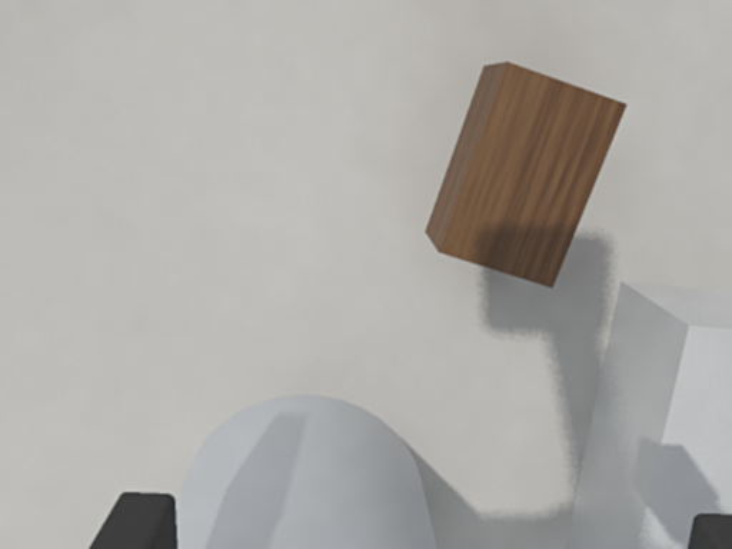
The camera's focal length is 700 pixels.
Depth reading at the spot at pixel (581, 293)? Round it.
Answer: Approximately 0.21 meters
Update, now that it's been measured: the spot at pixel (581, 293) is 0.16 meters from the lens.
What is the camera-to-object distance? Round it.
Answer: 0.16 meters
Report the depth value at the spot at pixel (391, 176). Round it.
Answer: Approximately 0.15 meters
